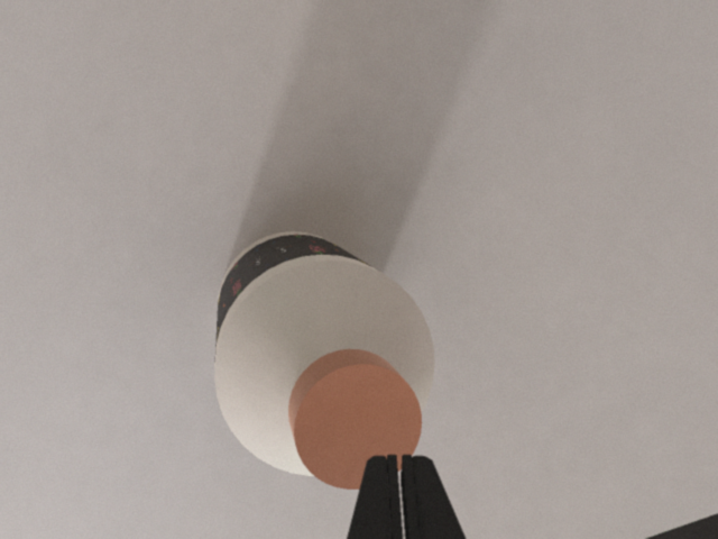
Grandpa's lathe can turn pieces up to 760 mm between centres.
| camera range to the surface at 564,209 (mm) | 301 |
